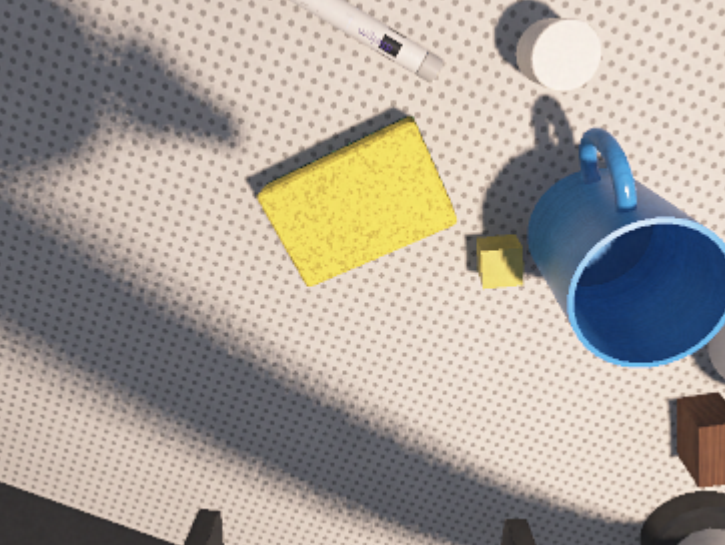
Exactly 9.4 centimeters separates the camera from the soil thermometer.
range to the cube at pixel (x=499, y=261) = 37.7 centimeters
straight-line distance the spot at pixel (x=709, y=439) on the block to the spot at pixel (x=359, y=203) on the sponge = 28.9 centimeters
